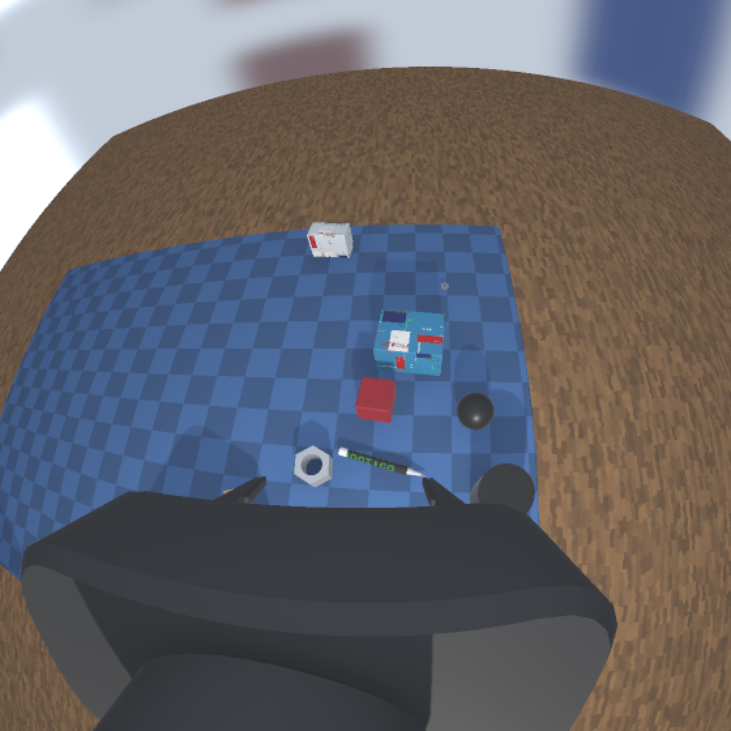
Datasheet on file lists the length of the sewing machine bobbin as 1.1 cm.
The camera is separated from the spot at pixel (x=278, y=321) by 51 cm.
